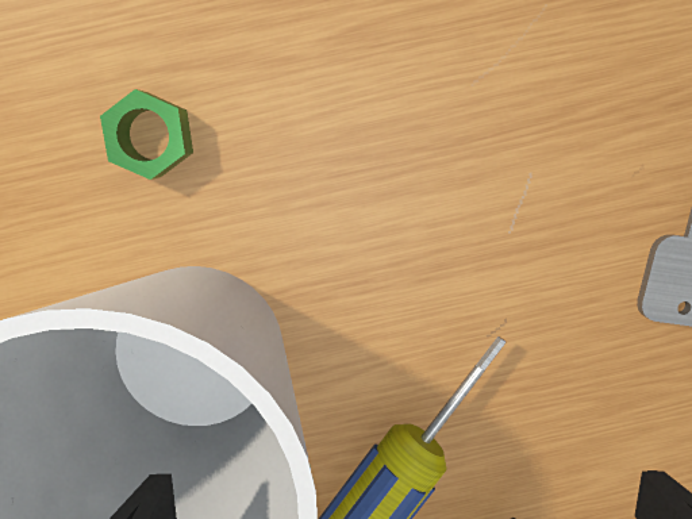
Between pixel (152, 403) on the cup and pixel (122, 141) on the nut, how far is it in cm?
7.3

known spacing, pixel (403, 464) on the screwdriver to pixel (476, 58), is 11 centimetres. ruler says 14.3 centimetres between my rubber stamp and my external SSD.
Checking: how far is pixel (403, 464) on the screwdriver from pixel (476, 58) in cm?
11

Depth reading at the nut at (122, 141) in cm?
14.8

